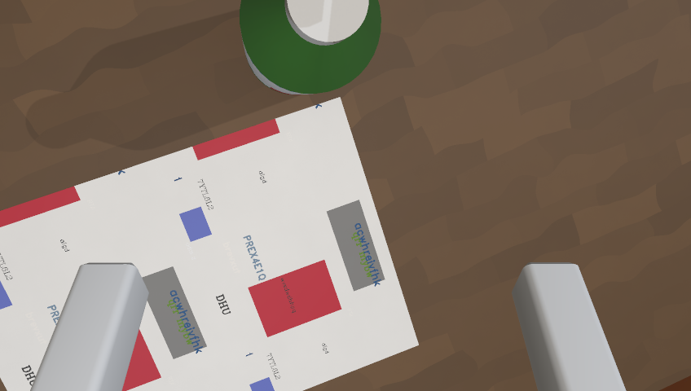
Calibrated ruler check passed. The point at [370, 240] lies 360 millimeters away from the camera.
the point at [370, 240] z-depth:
360 millimeters
